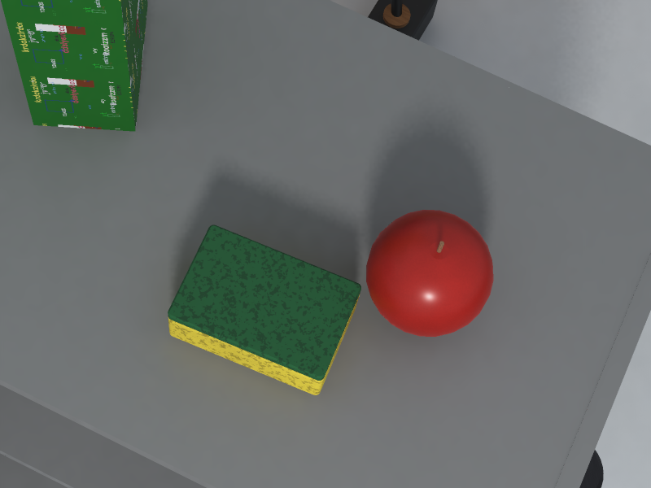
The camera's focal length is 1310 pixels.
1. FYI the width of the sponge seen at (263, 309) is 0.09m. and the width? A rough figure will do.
0.09m
